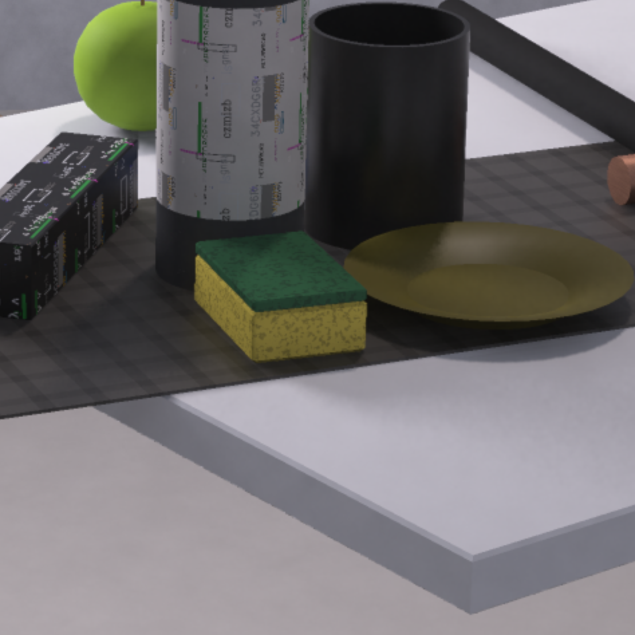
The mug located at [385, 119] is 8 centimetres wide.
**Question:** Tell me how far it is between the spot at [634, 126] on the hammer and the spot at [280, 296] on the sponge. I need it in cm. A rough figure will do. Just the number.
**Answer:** 37

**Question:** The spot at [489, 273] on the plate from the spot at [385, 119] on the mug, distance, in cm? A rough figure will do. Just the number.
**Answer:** 9

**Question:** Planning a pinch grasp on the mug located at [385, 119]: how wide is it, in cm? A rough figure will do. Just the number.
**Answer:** 8

